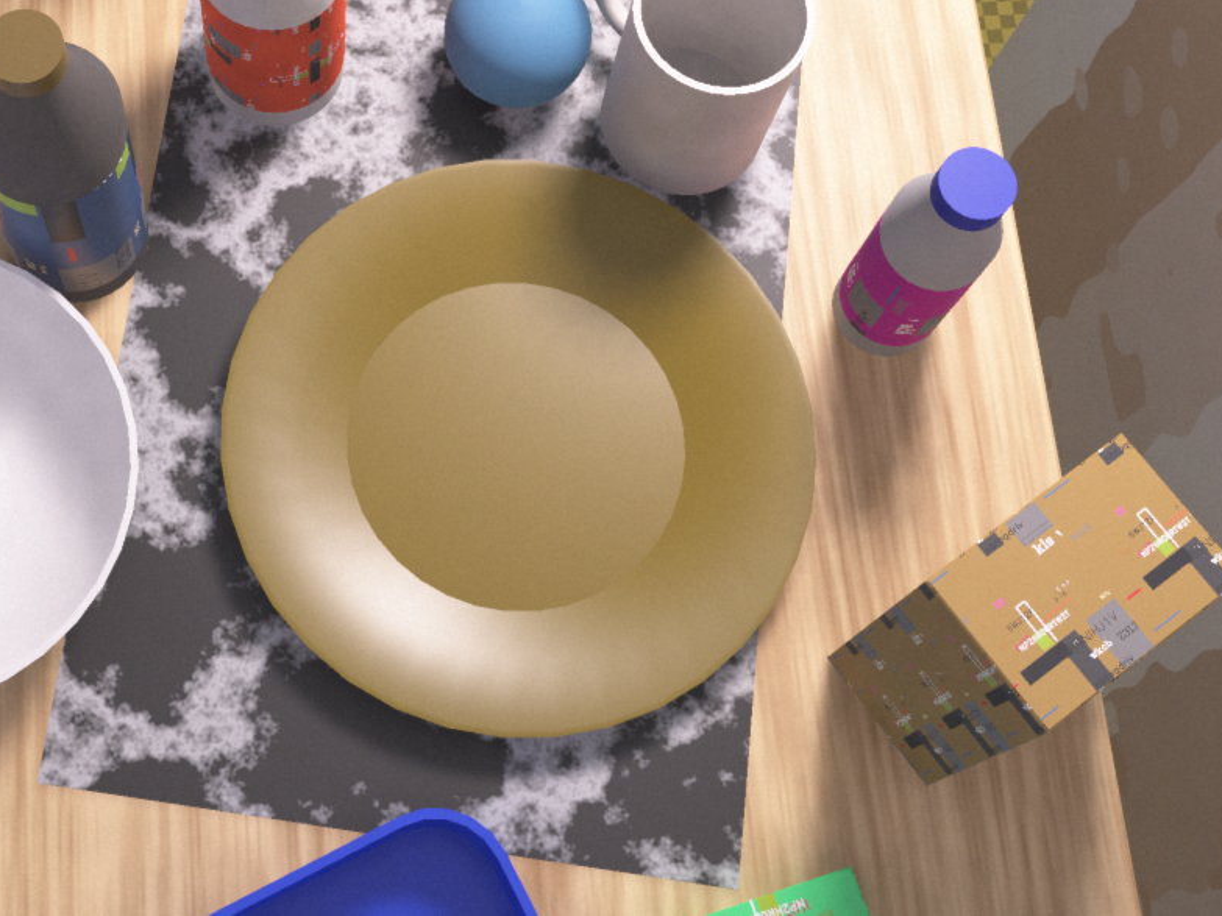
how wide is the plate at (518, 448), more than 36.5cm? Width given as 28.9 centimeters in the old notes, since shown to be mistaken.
no

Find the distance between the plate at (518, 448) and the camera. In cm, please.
93.6cm

